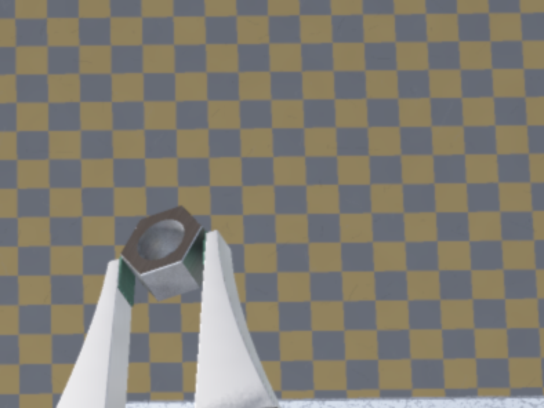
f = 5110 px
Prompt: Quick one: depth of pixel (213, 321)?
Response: 1.61 m.

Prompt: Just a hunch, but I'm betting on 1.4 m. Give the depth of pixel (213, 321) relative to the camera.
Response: 1.61 m.

